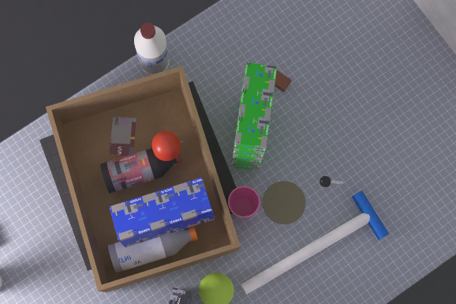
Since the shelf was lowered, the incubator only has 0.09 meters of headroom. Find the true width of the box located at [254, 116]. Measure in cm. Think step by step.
Distance ≈ 135.8 cm
Endpoints: (238, 114), (269, 119)
Apparent span = √((269 − 238)² + (119 − 114)²) = 31 px
Focal length ≈ 710 px
Actual span = distance × apparent span / focal length = 135.8 × 31 / 710 = 5.9 cm
